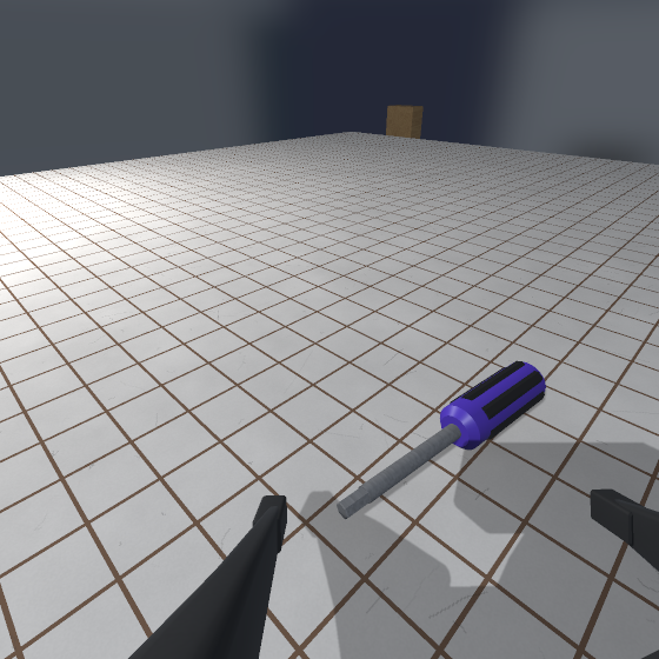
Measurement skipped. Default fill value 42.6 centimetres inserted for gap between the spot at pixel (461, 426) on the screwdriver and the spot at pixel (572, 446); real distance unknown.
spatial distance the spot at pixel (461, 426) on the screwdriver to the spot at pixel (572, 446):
5.1 centimetres.
